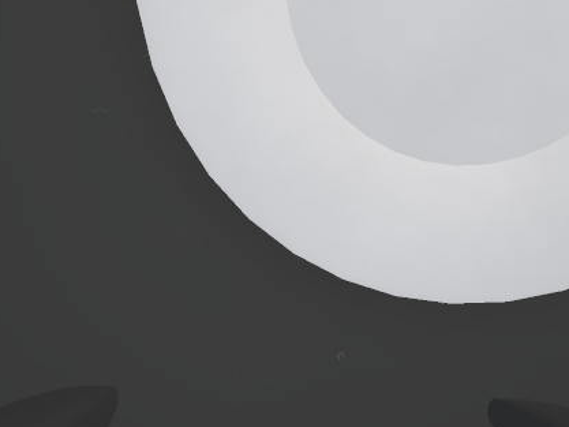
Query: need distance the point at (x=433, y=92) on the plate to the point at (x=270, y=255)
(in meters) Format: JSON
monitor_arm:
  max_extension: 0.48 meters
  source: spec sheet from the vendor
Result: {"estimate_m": 0.09}
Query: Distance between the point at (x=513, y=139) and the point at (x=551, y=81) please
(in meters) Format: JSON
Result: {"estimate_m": 0.025}
